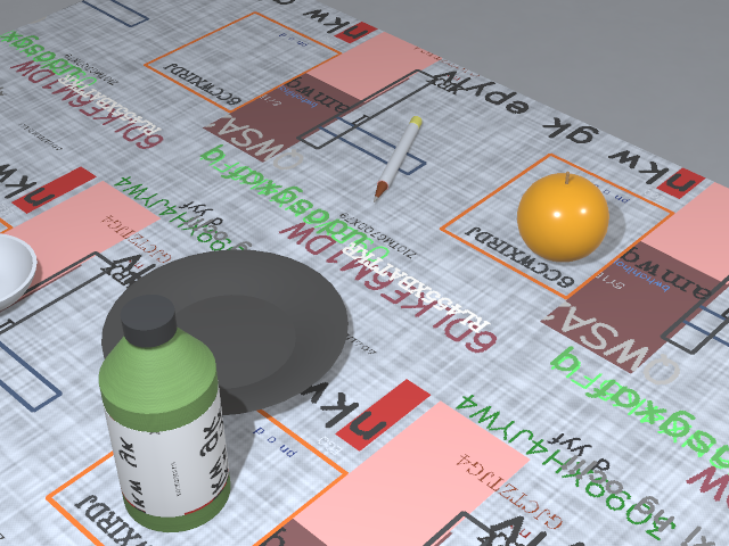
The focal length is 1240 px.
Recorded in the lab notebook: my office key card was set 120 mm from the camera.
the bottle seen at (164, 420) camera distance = 697 mm
